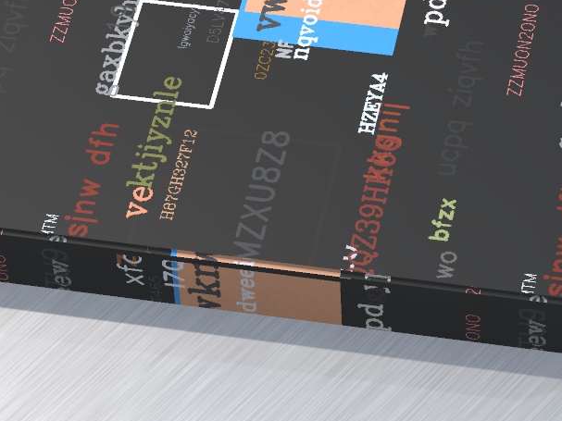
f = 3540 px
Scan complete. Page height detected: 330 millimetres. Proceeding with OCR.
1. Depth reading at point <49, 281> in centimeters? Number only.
73.8
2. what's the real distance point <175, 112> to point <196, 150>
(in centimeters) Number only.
1.2
